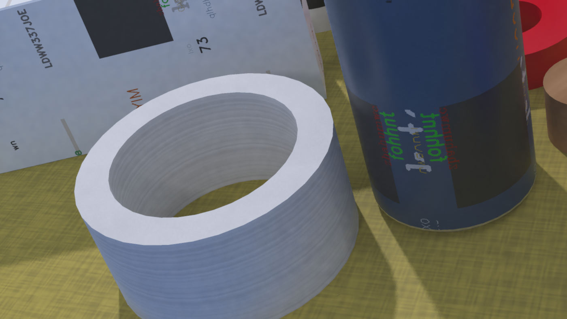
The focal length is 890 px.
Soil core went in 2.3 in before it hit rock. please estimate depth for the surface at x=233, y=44 16.3 in
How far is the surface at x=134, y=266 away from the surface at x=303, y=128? 3.2 in
